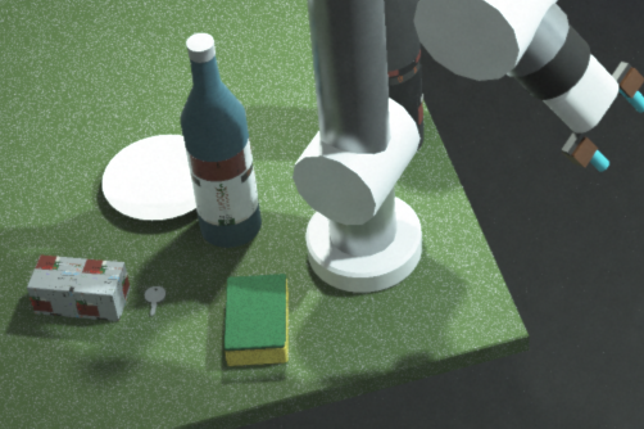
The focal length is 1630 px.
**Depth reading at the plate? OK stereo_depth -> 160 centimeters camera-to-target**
160 centimeters

